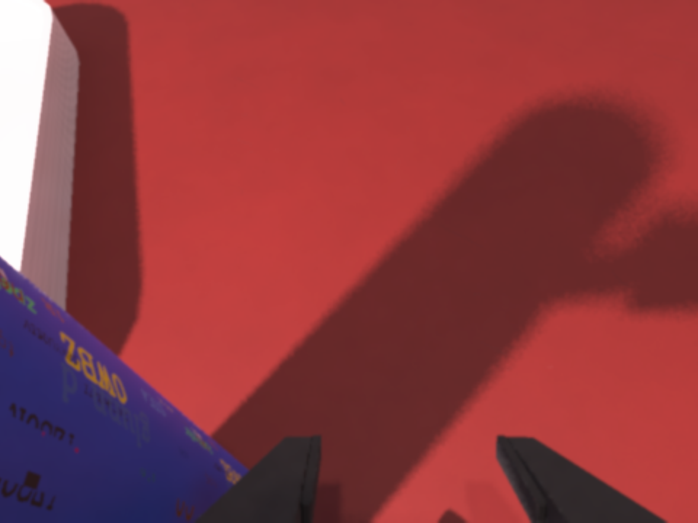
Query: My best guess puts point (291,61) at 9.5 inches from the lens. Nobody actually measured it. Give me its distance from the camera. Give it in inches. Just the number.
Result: 10.9
